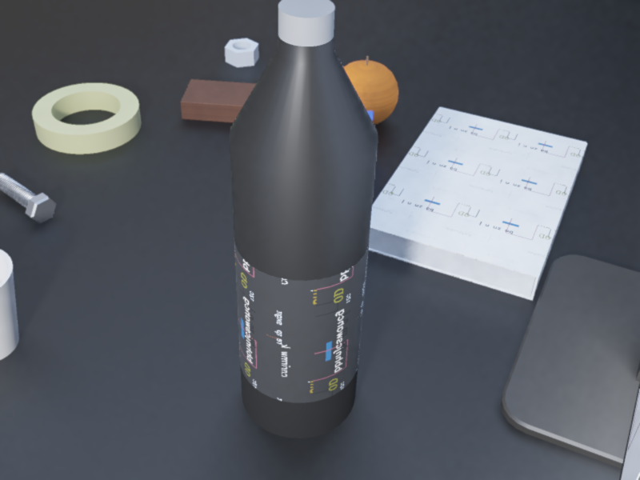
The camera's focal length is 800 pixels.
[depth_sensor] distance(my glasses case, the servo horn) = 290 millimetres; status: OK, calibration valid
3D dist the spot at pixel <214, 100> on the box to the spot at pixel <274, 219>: 491 millimetres
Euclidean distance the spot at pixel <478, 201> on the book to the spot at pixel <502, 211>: 26 millimetres
